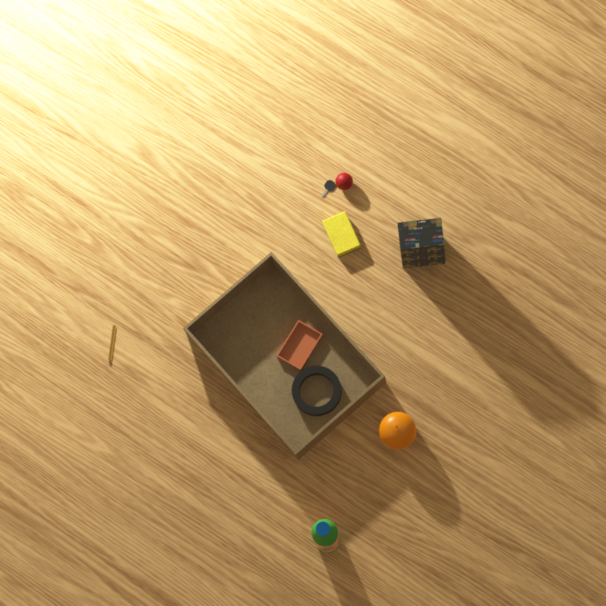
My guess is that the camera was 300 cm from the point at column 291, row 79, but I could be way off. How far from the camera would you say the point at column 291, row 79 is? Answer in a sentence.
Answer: The camera is separated from the point at column 291, row 79 by 533 cm.
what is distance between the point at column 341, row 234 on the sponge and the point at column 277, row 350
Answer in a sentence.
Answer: The point at column 341, row 234 on the sponge and the point at column 277, row 350 are 30 cm apart.
